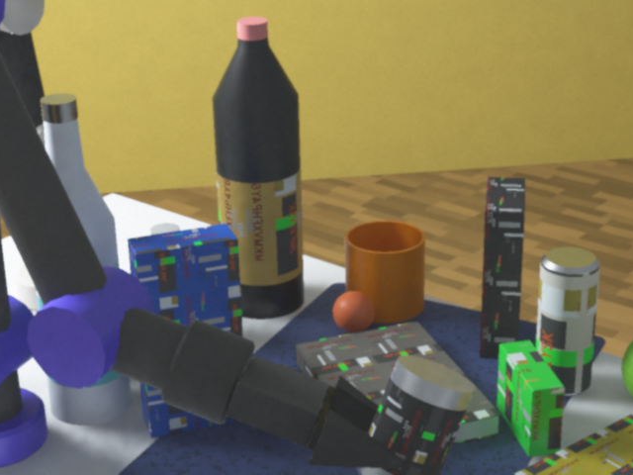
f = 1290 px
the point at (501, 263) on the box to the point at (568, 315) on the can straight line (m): 0.093
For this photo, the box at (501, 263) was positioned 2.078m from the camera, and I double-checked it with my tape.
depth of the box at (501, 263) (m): 2.078
